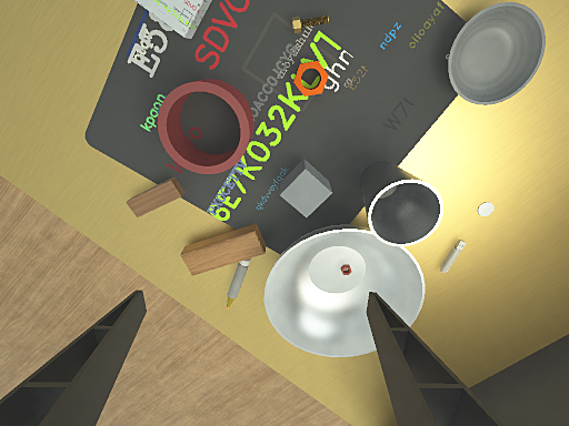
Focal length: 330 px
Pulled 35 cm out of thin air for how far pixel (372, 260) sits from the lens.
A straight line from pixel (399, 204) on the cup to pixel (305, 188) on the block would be 11 cm long.
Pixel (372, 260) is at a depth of 45 cm.
